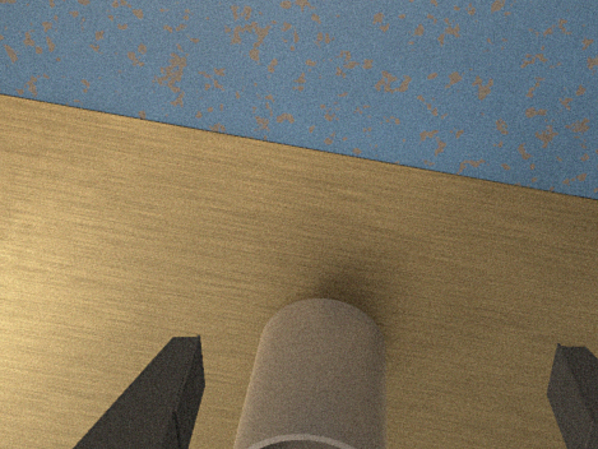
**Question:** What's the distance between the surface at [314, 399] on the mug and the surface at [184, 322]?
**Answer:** Close to 105mm.

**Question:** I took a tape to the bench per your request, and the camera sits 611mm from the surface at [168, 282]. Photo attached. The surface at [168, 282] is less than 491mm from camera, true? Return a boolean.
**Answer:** False

